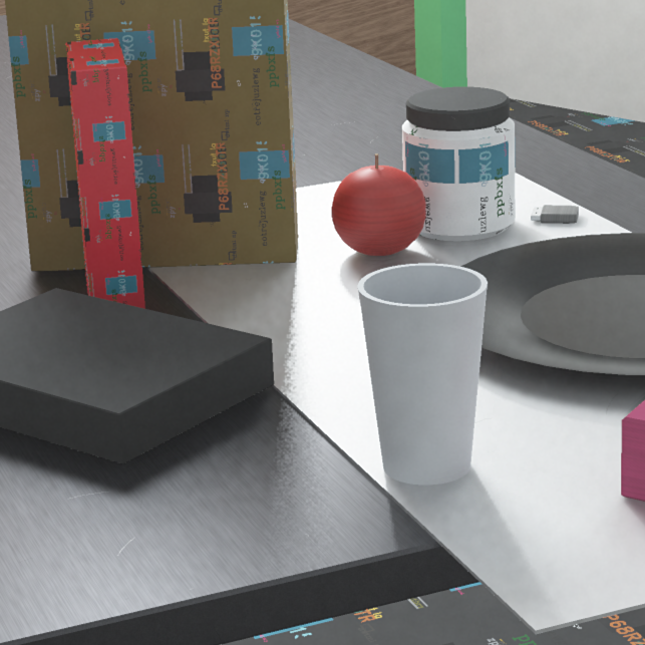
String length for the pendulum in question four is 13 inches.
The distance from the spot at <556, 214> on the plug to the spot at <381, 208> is 6.1 inches.
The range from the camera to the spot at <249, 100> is 51.9 inches.
